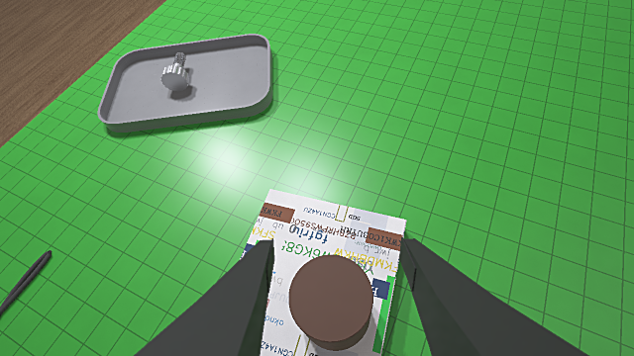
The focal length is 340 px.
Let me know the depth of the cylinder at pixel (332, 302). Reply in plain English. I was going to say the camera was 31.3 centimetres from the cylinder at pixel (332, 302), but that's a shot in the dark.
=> Somewhere near 25.3 centimetres.
